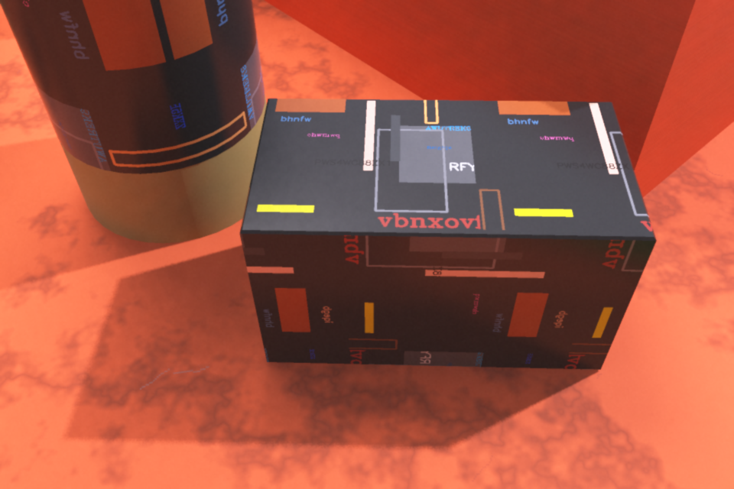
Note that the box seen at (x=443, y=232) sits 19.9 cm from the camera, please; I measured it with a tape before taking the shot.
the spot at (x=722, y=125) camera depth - 32.8 cm
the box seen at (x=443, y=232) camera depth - 19.9 cm
